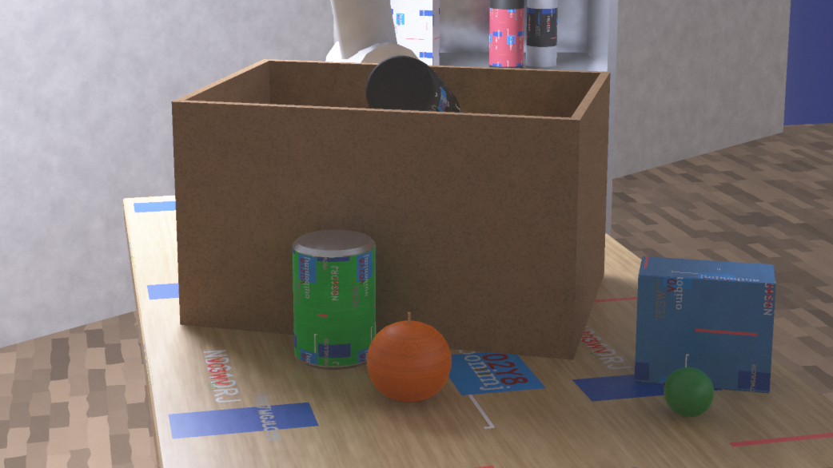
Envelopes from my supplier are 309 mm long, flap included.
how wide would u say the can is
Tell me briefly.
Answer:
About 72 mm.
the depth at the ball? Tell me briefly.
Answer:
Roughly 1123 mm.
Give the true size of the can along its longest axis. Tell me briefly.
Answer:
Roughly 123 mm.
